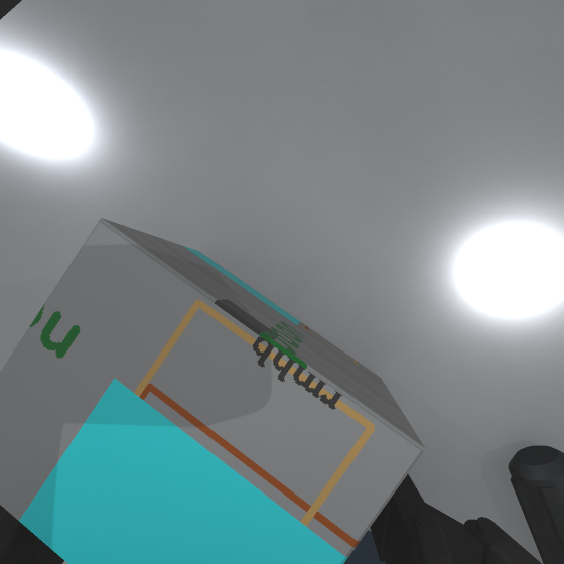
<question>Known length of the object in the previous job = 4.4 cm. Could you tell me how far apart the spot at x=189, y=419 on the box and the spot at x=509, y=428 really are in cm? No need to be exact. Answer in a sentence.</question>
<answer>The spot at x=189, y=419 on the box and the spot at x=509, y=428 are 11 cm apart.</answer>
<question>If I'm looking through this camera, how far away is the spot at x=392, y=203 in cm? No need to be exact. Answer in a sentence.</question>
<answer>The depth at the spot at x=392, y=203 is 14 cm.</answer>
